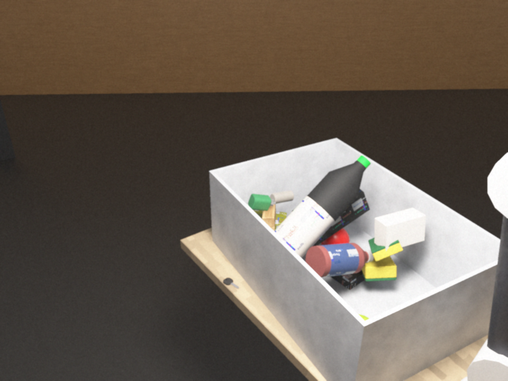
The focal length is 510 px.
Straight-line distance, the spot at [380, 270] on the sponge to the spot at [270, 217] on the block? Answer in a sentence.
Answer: The direct distance between the spot at [380, 270] on the sponge and the spot at [270, 217] on the block works out to 28.7 centimetres.
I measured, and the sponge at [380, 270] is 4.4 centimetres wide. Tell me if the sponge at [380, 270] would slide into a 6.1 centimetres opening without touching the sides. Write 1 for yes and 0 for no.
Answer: 1
